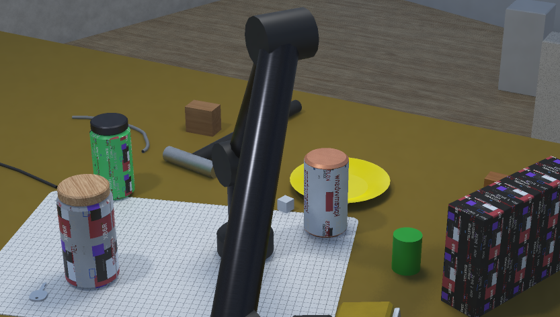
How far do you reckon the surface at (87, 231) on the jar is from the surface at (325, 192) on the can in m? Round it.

Around 0.4 metres.

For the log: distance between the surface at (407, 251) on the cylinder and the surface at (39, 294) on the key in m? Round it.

Around 0.5 metres.

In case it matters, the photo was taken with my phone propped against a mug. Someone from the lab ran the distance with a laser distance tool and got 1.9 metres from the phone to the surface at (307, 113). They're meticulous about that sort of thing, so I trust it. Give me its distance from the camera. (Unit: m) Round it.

1.9 metres.

